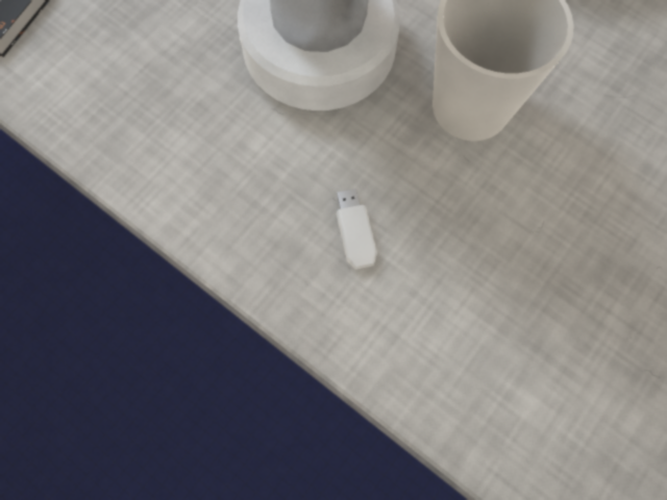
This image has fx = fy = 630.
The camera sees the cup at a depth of 15.3 inches.
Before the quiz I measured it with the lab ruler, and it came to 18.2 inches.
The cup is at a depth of 18.2 inches.
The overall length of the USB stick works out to 2.3 inches.
